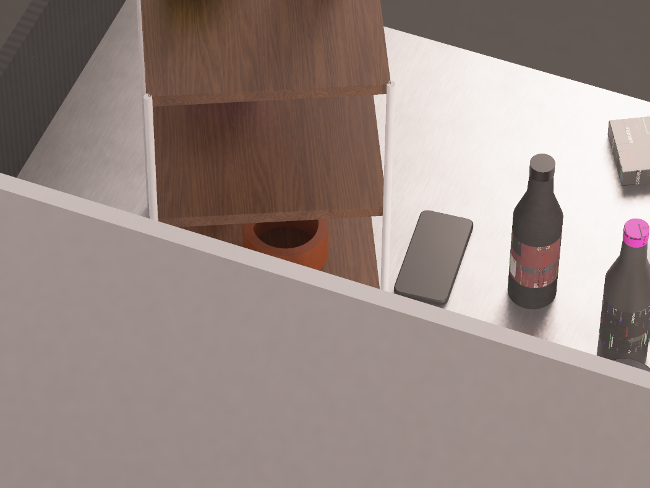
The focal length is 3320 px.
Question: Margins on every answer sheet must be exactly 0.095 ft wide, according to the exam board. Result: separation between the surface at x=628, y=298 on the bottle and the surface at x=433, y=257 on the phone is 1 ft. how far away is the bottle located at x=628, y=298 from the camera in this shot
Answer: 12.5 ft

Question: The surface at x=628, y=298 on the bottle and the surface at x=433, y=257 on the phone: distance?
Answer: 1 ft

